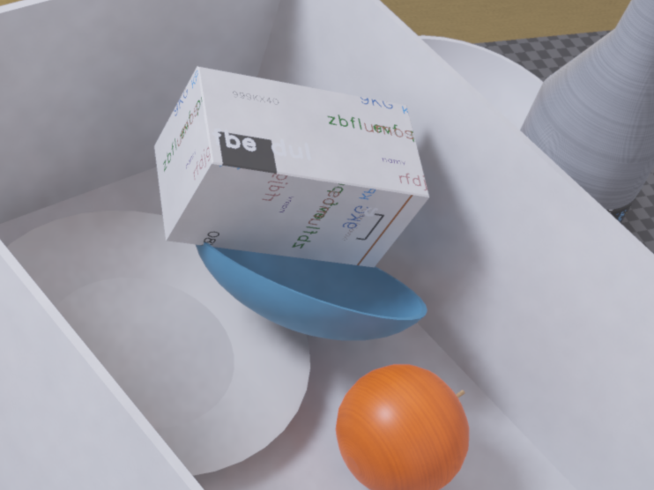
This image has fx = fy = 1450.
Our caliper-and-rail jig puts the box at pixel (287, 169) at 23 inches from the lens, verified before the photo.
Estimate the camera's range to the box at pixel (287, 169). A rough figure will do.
No need to estimate: it's 23 inches.

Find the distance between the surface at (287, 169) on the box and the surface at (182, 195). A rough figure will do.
I get 2 inches.

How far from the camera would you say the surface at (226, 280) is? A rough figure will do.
Depth: 24 inches.

